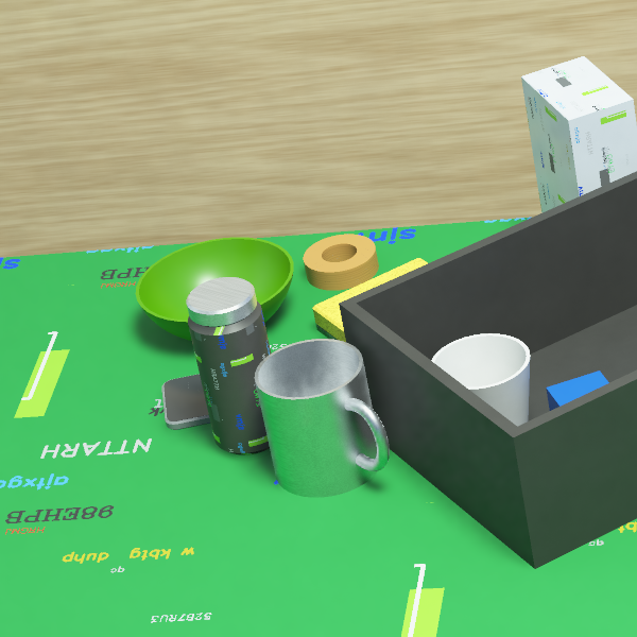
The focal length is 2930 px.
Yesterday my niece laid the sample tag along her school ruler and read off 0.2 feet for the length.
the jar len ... 0.5 feet
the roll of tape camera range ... 8.5 feet
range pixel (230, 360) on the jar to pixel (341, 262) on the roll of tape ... 0.9 feet
